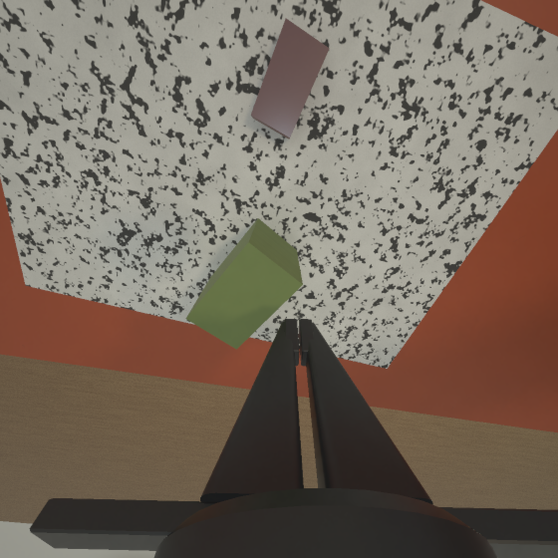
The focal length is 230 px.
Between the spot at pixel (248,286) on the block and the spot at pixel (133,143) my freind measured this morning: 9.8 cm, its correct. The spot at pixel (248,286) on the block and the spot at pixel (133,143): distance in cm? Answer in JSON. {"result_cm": 9.8}
